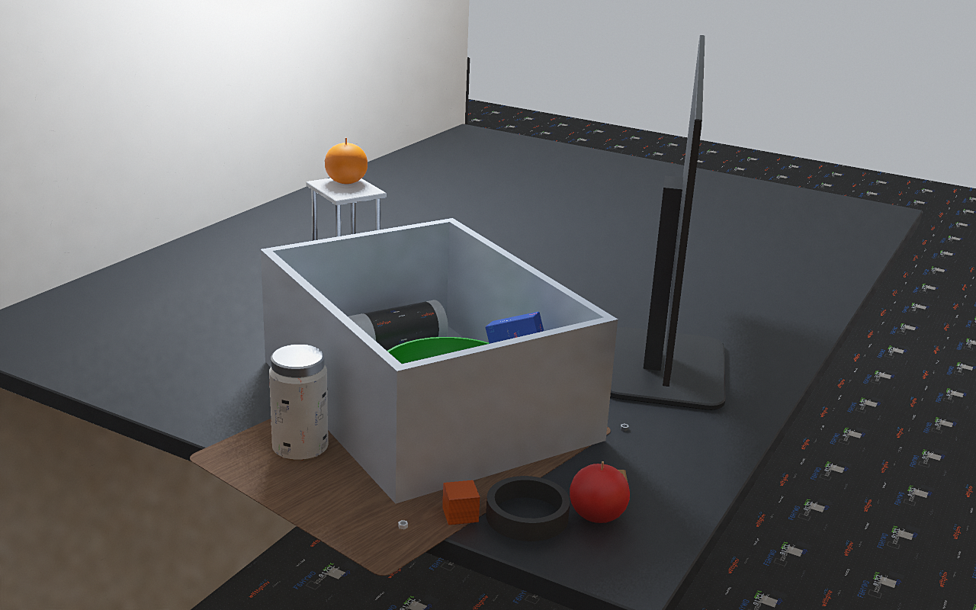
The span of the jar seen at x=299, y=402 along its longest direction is 0.14 meters.
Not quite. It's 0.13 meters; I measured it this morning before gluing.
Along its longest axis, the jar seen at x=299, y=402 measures 0.13 meters.
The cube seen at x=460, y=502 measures 0.04 meters across.
